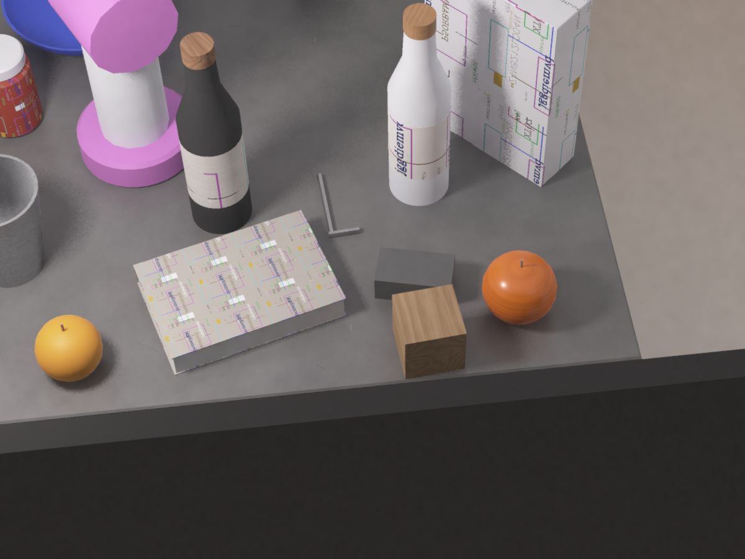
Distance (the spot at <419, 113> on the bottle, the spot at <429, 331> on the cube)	0.21 meters.
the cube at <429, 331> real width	0.06 meters.
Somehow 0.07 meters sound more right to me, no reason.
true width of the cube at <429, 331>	0.06 meters.
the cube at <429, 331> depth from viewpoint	1.41 meters.
